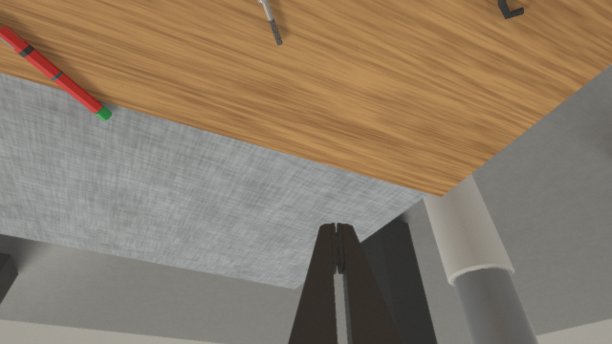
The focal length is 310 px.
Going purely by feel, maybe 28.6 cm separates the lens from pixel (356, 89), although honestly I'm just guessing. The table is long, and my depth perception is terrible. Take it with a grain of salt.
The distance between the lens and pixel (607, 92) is 113.8 cm.
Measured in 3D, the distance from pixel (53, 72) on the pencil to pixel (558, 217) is 227.1 cm.
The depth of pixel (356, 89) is 23.3 cm.
